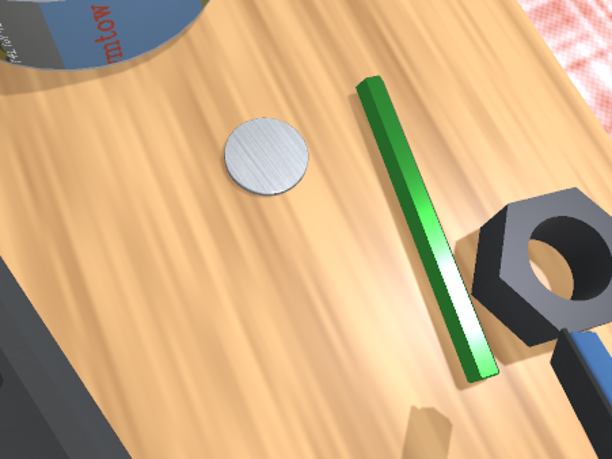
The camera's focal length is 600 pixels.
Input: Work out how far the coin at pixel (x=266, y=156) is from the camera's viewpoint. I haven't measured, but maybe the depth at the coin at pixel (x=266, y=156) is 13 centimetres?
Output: 15.5 centimetres, roughly.
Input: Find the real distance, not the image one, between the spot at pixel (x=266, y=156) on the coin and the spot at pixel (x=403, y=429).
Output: approx 7.4 centimetres
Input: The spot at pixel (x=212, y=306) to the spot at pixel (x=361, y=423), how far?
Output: About 4.3 centimetres, straight-line.
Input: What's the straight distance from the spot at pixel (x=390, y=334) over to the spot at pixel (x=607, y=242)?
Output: roughly 5.5 centimetres
